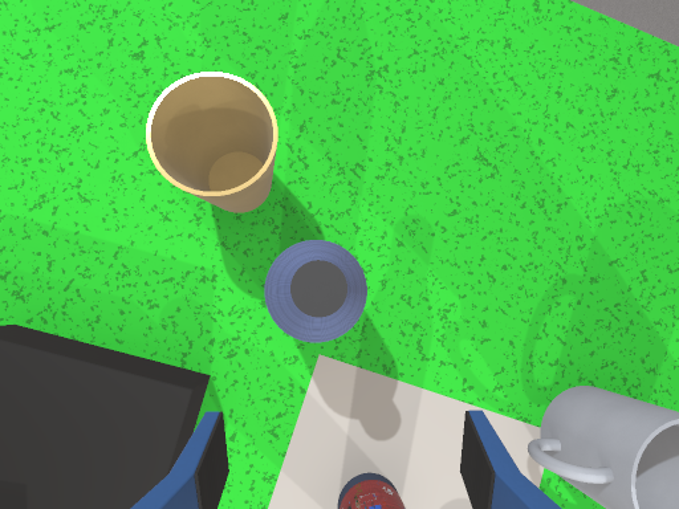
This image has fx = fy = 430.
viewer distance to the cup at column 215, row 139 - 0.362 meters
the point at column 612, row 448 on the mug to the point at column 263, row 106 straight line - 0.344 meters
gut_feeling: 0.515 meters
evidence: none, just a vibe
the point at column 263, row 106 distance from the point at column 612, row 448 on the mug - 0.344 meters
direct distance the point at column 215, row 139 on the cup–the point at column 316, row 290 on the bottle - 0.202 meters
